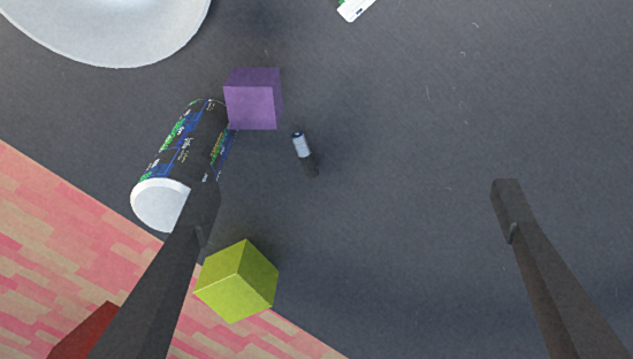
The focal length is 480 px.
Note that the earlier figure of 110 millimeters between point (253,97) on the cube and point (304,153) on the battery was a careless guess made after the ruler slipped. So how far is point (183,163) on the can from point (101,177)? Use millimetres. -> 200 millimeters
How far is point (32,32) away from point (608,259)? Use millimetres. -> 613 millimeters
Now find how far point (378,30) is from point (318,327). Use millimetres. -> 412 millimeters
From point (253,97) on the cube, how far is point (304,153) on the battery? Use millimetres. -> 87 millimeters
